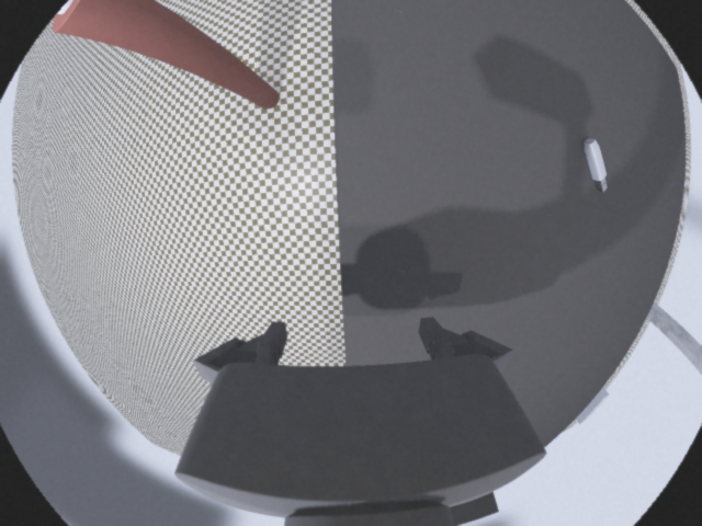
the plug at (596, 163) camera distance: 0.1 meters
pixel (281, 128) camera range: 0.813 meters
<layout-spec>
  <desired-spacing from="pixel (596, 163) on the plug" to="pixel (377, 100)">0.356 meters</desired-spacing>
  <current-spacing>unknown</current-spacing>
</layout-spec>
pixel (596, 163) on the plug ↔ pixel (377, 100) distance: 0.169 meters
